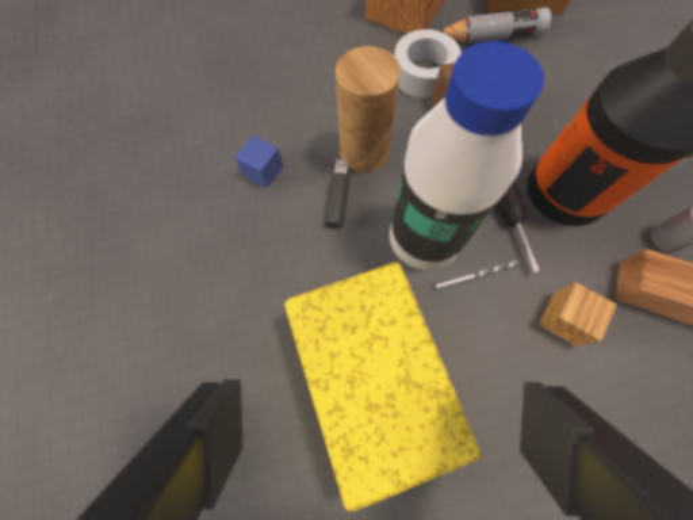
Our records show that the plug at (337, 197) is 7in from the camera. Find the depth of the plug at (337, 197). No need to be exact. 7in
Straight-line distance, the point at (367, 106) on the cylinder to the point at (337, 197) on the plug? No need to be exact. 2in
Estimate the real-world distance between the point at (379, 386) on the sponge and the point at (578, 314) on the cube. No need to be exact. 3in
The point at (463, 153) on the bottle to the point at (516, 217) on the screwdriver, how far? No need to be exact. 3in
